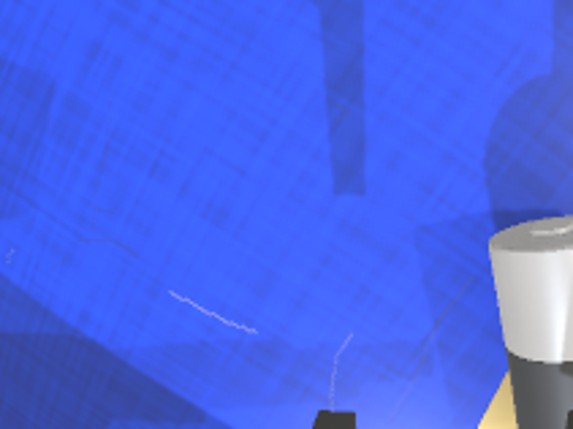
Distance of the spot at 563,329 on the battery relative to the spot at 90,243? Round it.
11 cm
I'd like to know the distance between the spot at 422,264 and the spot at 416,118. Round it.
Around 3 cm.
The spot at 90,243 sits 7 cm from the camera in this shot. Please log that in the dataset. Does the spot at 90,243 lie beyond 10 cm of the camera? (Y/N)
N
